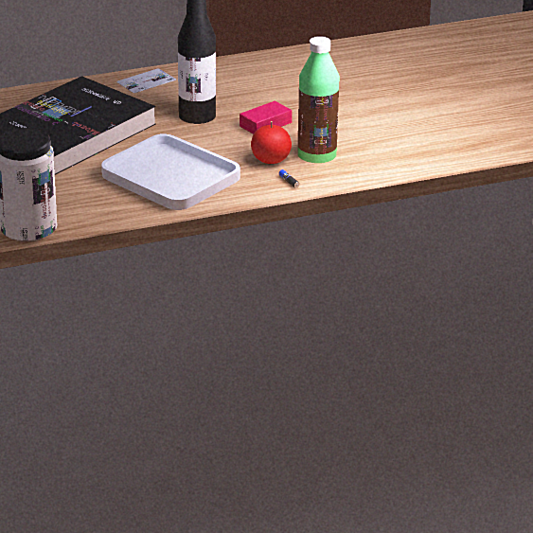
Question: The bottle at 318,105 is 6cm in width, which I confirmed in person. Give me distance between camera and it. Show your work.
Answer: Physical size ≈ 6.0 cm (given)
Opposite edges: (298, 99), (338, 100)
Size in the image = √((338 - 298)² + (100 - 99)²) = 40 px
Focal length ≈ 1750 px
Depth = focal length · physical size / size in the image = 1750 · 6.0 / 40 = 262.5 cm
